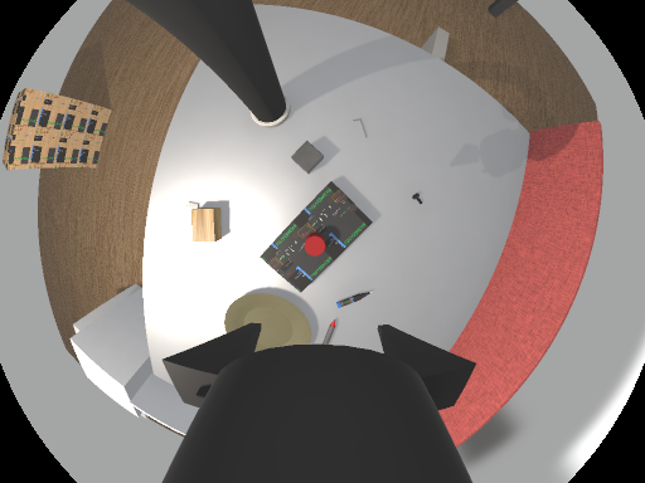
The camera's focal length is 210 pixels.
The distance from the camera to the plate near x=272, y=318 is 52.6 cm.
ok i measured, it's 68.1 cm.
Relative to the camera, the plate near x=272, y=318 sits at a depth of 68.1 cm.
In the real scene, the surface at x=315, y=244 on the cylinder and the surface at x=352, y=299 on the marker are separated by 24.2 cm, point to point.
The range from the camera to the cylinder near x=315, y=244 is 53.4 cm.
